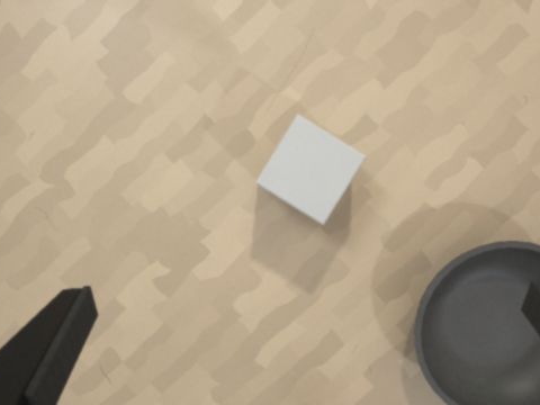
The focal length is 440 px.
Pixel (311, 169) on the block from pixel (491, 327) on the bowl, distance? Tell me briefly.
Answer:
They're about 12.1 cm apart.
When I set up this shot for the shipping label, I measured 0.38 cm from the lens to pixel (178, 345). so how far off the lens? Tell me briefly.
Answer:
That 0.38 cm doesn't fit this picture. I'd estimate 21.7 cm.
